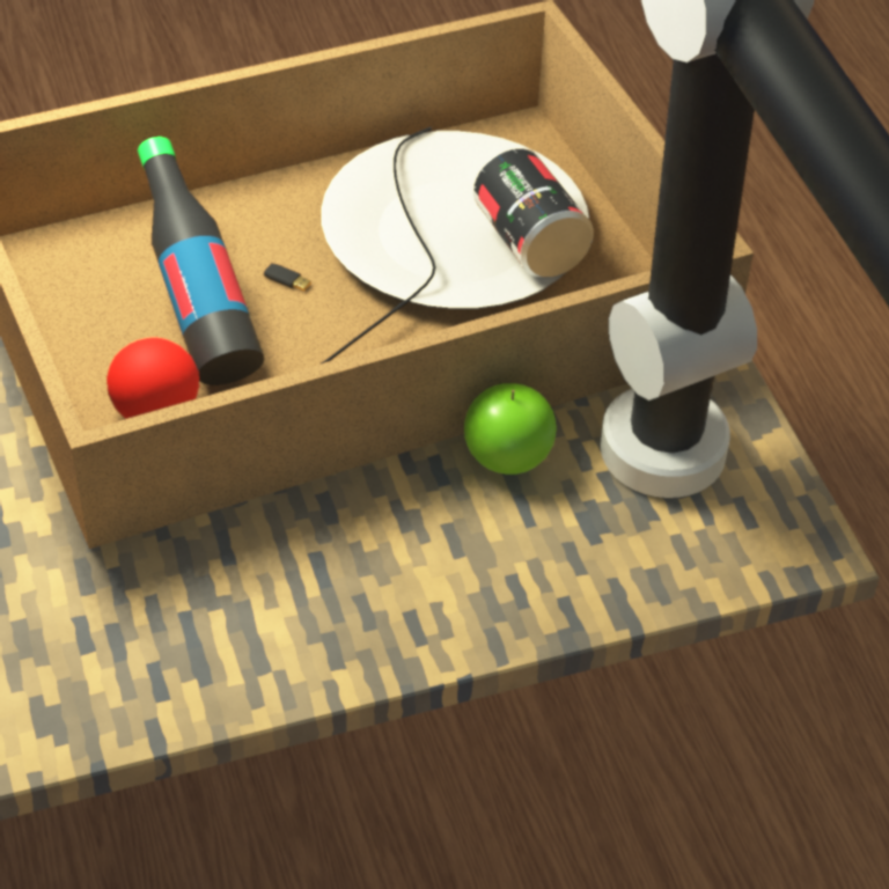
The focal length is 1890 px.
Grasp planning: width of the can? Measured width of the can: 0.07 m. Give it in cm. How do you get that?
True size ~ 7.0 cm, as given
Answer: 7.0 cm
